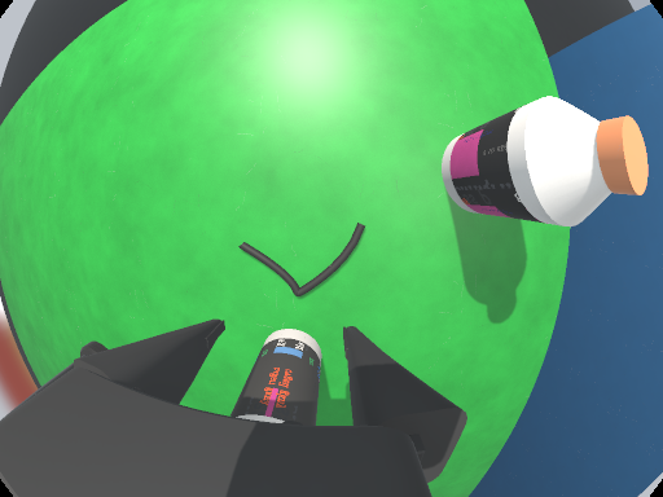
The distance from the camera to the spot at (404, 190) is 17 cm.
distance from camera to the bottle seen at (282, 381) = 13 cm
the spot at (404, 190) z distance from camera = 17 cm
